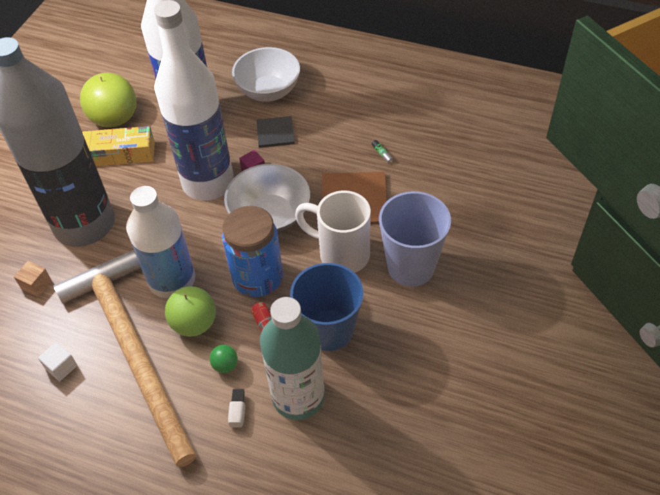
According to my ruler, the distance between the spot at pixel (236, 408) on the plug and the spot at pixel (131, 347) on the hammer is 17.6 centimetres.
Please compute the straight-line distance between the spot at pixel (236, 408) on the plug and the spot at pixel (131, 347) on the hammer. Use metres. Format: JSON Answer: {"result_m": 0.176}
